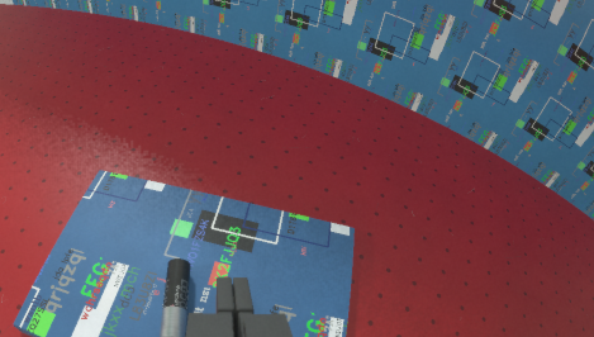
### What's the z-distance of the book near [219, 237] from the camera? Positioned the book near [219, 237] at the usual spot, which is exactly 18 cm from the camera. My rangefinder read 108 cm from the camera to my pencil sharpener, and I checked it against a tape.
18 cm.

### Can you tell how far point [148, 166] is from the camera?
About 22 cm.

